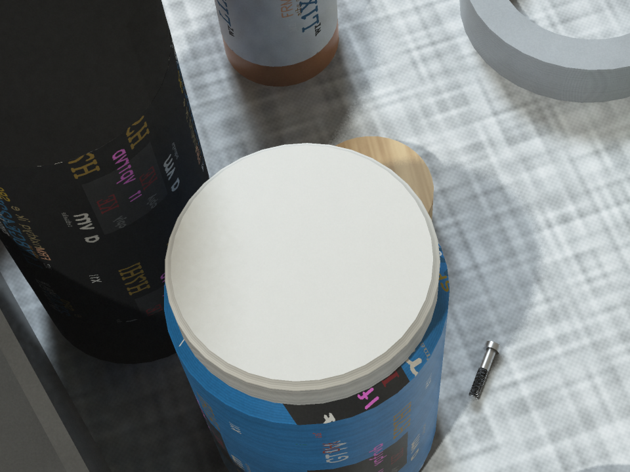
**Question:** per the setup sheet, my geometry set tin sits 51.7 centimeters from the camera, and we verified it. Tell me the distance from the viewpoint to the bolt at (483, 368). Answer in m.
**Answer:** about 0.45 m

